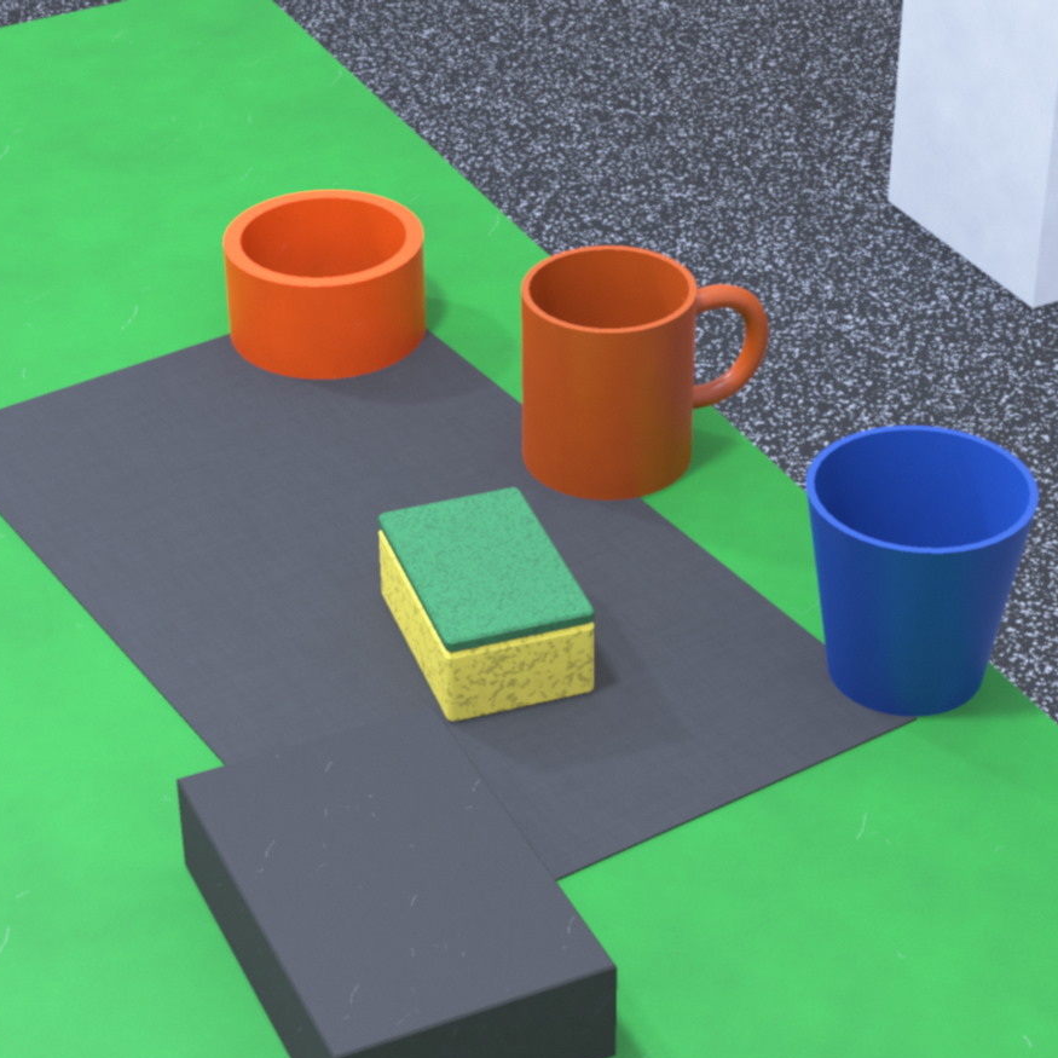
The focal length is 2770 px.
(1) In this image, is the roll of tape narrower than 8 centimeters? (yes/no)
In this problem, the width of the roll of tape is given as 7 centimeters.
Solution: Yes.
